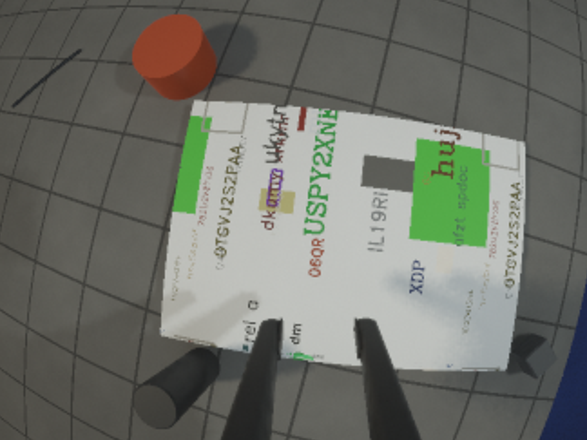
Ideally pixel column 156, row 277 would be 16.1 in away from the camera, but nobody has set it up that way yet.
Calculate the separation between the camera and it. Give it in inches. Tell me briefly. That's 7.6 in.
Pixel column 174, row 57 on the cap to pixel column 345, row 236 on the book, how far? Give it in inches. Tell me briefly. I'd say 5.2 in.
